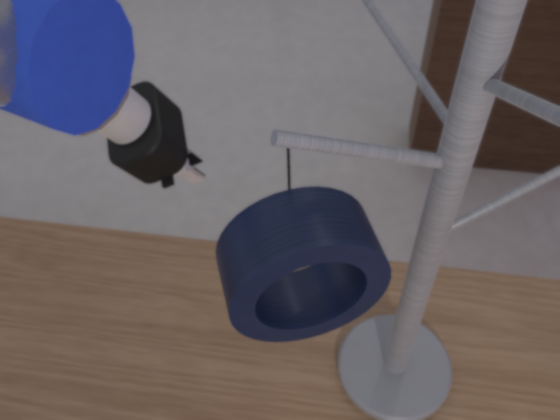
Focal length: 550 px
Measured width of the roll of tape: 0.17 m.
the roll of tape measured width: 0.17 m
